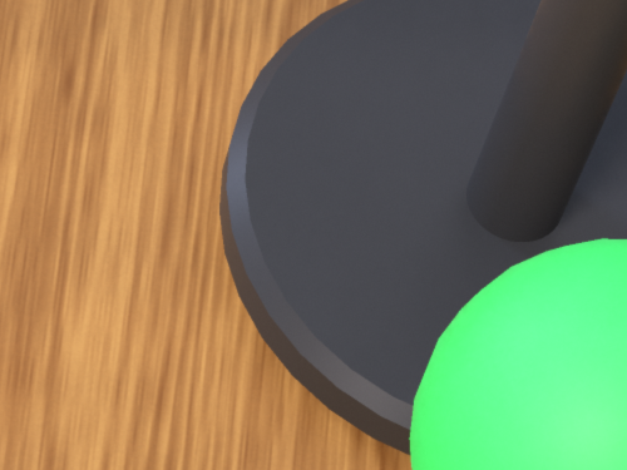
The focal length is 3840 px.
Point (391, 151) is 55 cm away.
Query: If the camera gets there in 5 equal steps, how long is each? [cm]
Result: 11
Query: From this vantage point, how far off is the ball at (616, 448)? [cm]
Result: 41.7
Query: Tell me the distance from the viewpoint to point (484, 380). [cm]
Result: 42.5
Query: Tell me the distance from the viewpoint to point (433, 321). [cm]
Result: 53.6
